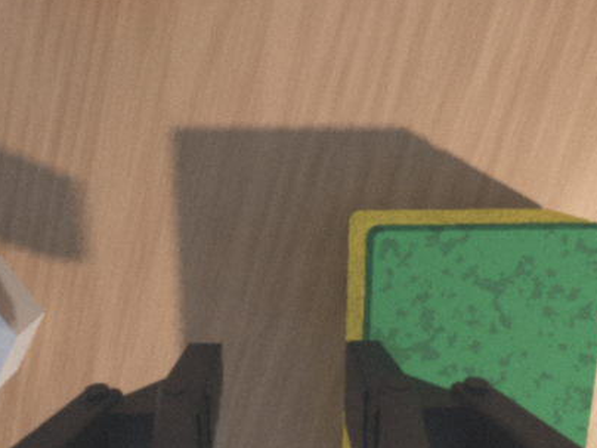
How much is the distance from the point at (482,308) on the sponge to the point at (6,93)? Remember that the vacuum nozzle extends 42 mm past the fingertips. Around 149 mm.
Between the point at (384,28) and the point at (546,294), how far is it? Around 89 mm.
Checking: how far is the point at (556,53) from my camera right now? Around 162 mm.
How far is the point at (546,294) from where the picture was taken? Around 142 mm.
